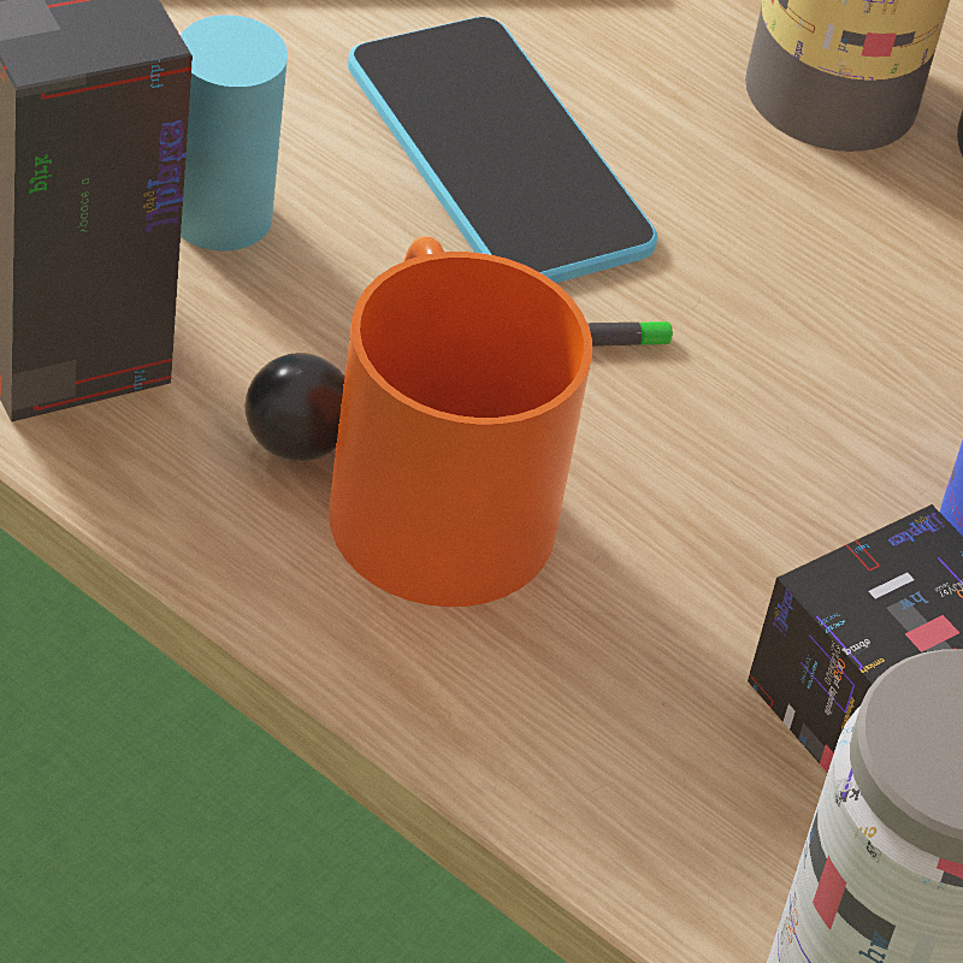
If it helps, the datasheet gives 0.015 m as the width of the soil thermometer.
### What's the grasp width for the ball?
0.035 m

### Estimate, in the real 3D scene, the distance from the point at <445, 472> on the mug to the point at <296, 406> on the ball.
0.086 m

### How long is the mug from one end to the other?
0.127 m

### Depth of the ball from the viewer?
1.153 m

